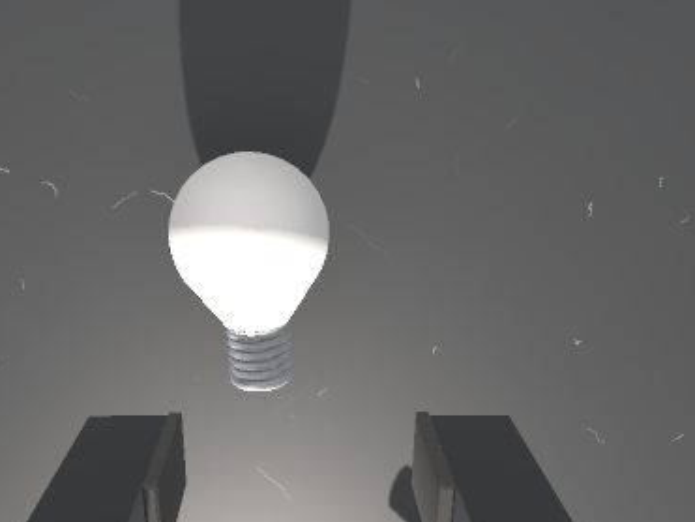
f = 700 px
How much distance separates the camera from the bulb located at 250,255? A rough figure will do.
9 in
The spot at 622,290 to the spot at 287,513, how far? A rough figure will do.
7 in
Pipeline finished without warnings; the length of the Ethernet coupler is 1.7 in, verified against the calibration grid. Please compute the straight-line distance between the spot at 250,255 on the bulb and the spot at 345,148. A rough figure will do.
3 in
